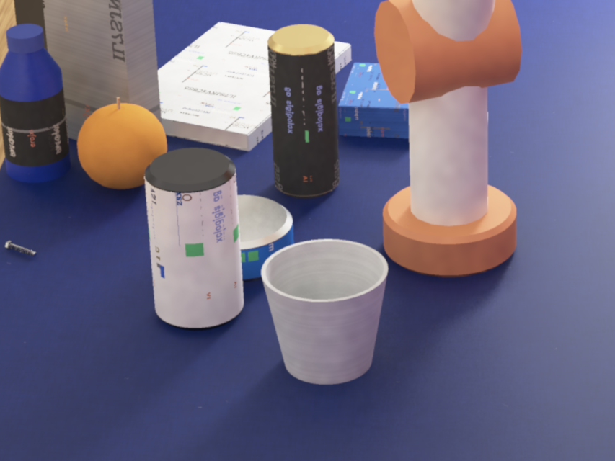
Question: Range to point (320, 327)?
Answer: About 1.67 metres.

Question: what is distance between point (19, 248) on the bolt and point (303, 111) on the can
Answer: About 0.25 metres.

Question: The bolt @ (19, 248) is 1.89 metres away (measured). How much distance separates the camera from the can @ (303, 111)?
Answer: About 1.91 metres.

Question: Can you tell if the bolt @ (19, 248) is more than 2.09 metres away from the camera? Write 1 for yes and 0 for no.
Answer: 0

